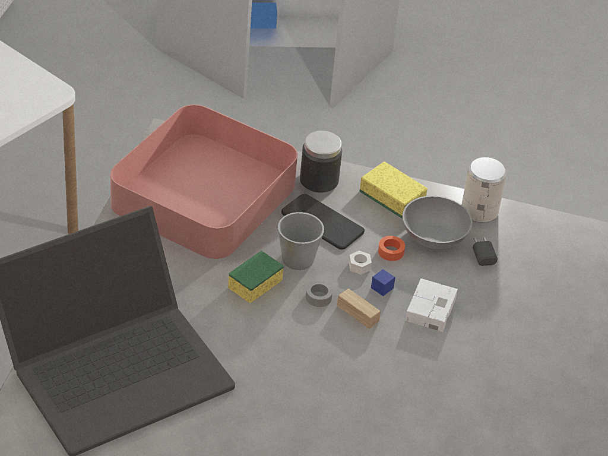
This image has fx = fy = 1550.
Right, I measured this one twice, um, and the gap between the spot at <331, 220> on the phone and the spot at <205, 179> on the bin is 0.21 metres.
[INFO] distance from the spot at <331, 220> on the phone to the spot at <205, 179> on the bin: 0.21 metres
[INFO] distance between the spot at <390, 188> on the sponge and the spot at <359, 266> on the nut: 0.17 metres
